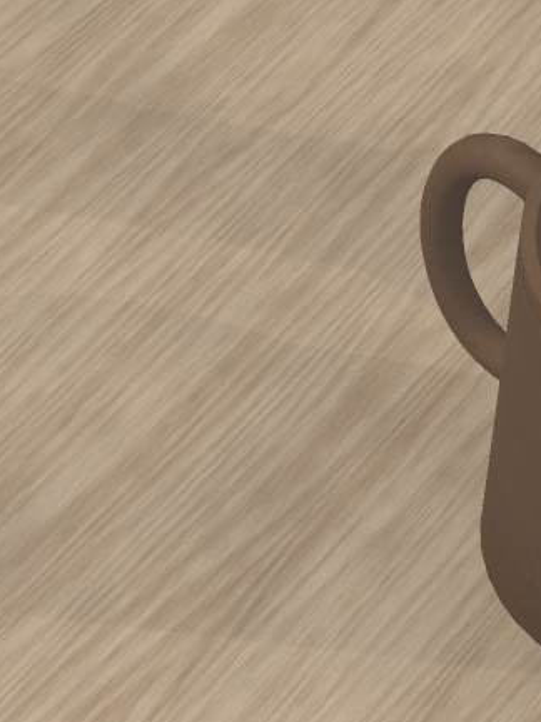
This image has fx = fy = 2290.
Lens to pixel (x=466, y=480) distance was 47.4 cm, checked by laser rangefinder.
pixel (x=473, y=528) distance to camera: 46.7 cm
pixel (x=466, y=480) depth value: 47.4 cm
